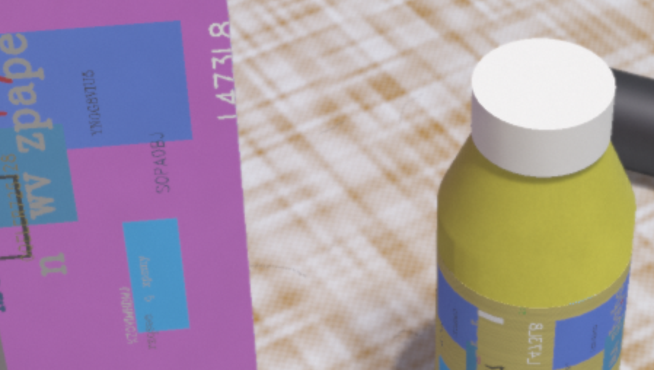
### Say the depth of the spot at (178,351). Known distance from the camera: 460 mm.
460 mm.

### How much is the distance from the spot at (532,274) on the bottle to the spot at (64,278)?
~109 mm.

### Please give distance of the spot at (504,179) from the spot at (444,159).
~150 mm.

